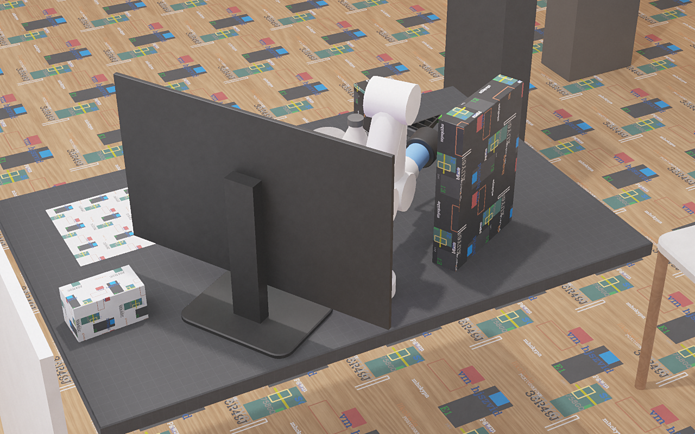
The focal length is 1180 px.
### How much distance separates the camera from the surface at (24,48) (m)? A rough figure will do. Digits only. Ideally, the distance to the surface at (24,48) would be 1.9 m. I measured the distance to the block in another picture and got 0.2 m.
4.7

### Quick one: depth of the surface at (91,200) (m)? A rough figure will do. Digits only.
2.3

